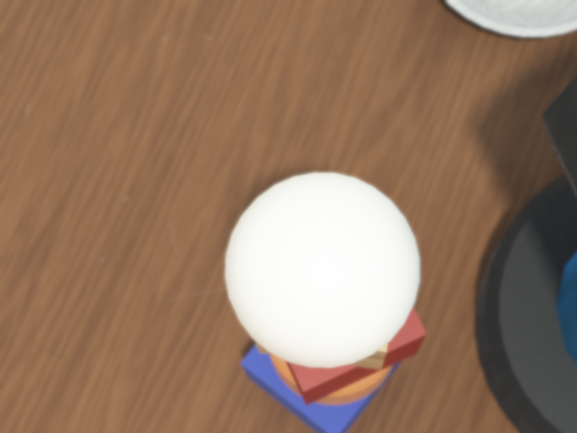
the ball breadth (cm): 4
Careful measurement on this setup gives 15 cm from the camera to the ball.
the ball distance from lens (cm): 15
